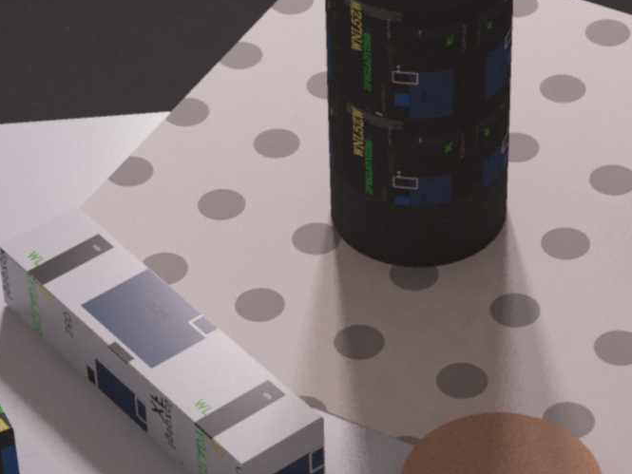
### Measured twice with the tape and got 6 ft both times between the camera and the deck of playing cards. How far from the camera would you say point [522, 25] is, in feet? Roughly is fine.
5 ft

